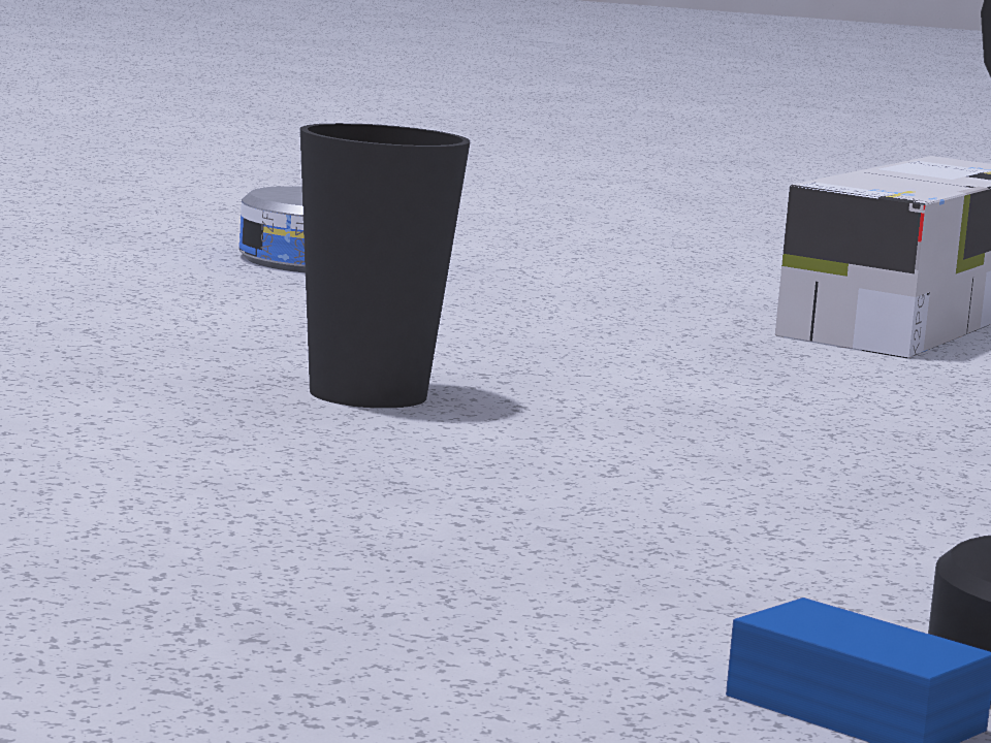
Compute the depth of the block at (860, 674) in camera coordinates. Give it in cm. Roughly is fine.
69
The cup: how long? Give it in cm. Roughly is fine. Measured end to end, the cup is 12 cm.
12
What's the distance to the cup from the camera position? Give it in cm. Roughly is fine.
99
